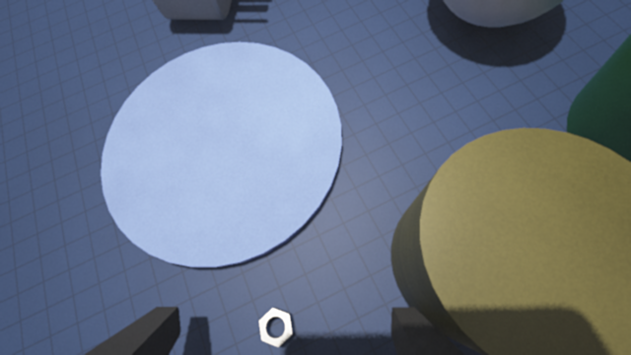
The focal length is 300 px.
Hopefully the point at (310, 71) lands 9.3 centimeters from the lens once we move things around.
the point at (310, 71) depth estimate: 12.7 centimeters
